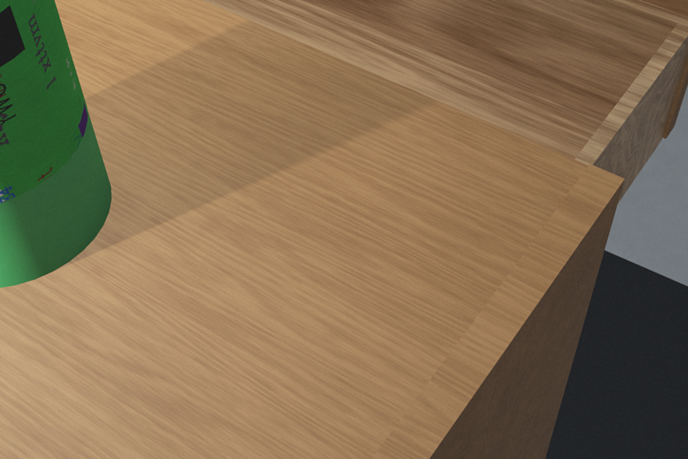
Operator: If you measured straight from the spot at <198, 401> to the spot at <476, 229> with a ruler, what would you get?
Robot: Approximately 0.117 m.
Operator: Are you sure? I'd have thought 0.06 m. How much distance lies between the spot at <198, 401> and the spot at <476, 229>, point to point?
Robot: Approximately 0.117 m.
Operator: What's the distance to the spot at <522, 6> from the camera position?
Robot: Approximately 0.527 m.
